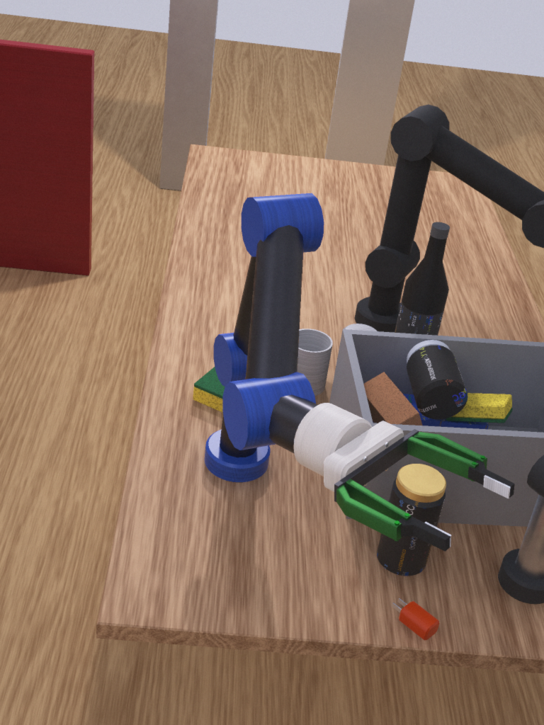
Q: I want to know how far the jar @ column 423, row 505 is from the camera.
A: approx. 130.1 centimeters
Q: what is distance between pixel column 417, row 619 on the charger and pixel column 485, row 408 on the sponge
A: approx. 37.3 centimeters
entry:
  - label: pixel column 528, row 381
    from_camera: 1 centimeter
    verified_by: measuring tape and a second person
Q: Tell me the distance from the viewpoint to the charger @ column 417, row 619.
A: approx. 128.1 centimeters
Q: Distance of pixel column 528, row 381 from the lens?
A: About 164.9 centimeters, going by the photo. Is 1 centimeter a typo?
